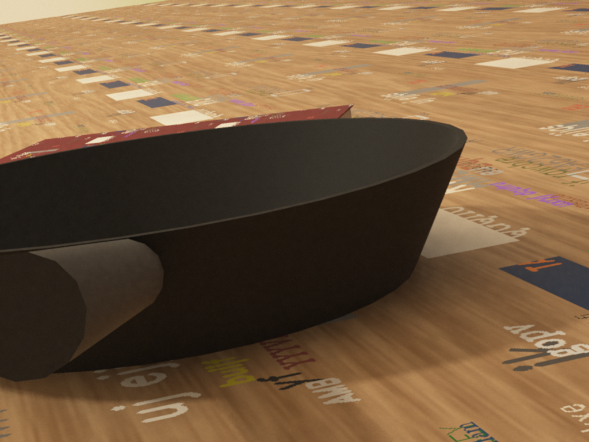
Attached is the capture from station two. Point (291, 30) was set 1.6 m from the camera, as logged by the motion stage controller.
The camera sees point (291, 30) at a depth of 1.6 m.
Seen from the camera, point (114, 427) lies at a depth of 0.286 m.
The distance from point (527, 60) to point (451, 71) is 0.051 m.
